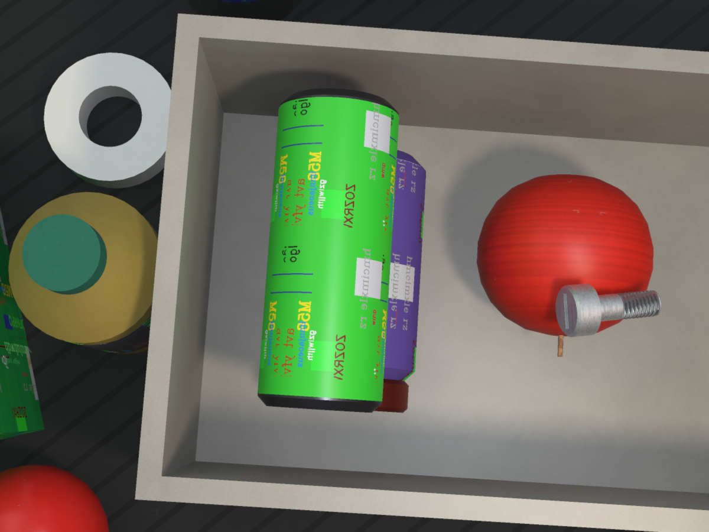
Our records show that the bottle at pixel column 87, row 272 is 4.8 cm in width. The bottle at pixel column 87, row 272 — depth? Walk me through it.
Actual size = 4.8 cm (given)
Opposite edges: (9, 264), (154, 277)
Size in pixels = sqrt((154 - 9)^2 + (277 - 264)^2) = 146 px
Focal length: about 1080 px
Distance from the camera = focal length * actual size / size in pixels = 1080 * 4.8 / 146 = 35.5 cm
